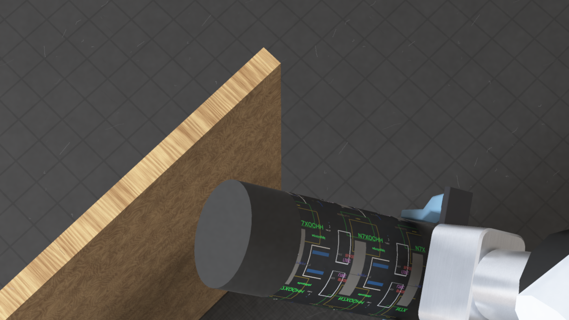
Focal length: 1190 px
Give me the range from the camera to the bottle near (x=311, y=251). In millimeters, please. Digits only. 810
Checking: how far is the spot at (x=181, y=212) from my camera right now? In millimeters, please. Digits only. 1079
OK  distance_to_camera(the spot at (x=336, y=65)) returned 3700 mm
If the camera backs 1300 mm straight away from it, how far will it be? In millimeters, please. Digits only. 5000
